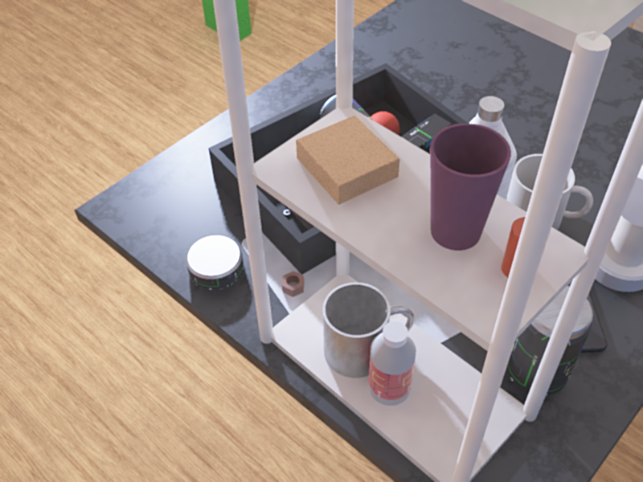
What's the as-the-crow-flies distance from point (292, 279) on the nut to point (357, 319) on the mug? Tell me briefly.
13.3 centimeters or so.

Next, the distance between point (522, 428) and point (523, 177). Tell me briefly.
Looks like 42.1 centimeters.

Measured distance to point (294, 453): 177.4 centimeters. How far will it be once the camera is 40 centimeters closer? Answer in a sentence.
That comes to 137.4 centimeters.

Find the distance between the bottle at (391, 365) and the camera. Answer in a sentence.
That's 90.8 centimeters.

